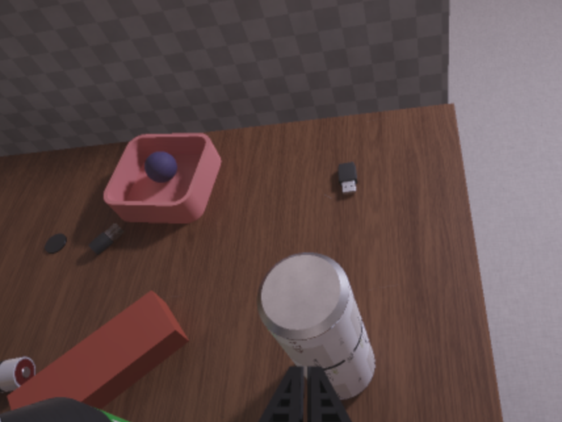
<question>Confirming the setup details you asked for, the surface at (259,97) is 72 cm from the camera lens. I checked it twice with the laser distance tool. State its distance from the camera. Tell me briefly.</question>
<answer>That's 72 cm.</answer>
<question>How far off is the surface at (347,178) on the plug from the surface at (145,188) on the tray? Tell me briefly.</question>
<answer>22.2 cm</answer>
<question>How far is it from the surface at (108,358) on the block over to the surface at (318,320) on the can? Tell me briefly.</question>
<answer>22.5 cm</answer>
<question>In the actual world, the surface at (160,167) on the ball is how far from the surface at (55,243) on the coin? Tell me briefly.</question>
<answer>I get 13.7 cm.</answer>
